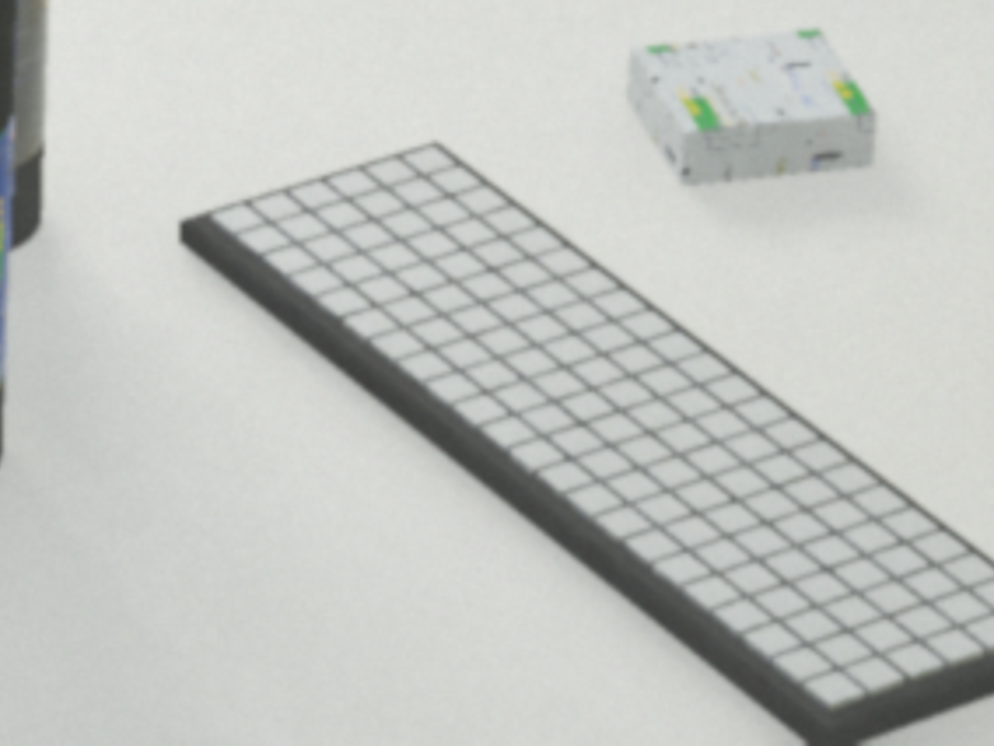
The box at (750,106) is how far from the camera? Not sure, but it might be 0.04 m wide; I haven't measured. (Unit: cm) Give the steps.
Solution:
Actual span ≈ 9.5 cm
Opposite edges: (637, 118), (863, 95)
Span in the image = √((863 − 637)² + (118 − 95)²) = 227 px
Focal length ≈ 8480 px
Depth = focal length × actual span ÷ span in the image = 8480 × 9.5 ÷ 227 = 354.9 cm
